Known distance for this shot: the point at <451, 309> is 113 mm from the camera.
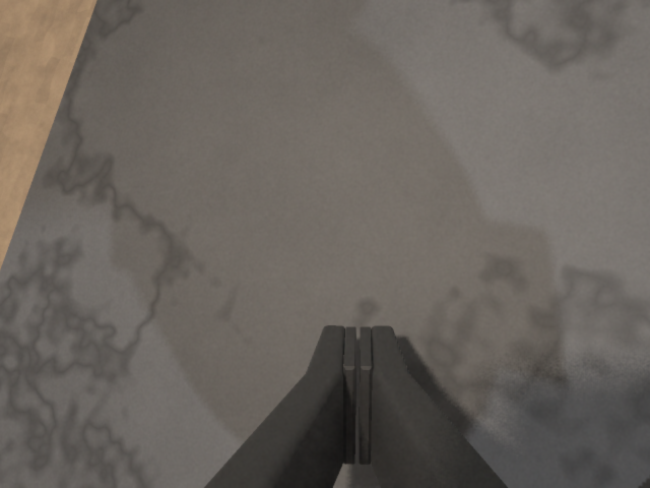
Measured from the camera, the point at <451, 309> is 113 mm away.
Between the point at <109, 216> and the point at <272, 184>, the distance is 51 mm.
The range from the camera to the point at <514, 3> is 120 mm.
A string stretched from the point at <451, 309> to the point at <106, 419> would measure 94 mm.
